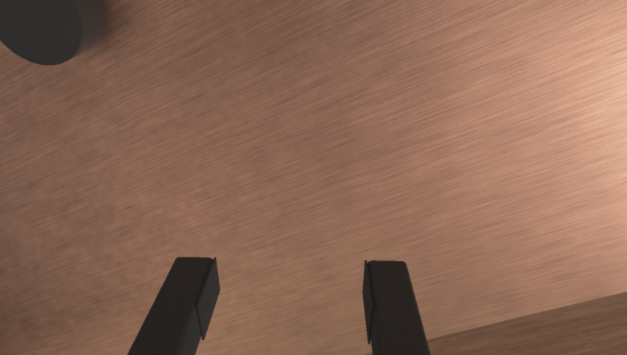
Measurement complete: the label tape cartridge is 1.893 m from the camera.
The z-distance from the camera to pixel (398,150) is 0.193 m.
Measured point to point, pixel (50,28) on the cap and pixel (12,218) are 0.124 m apart.
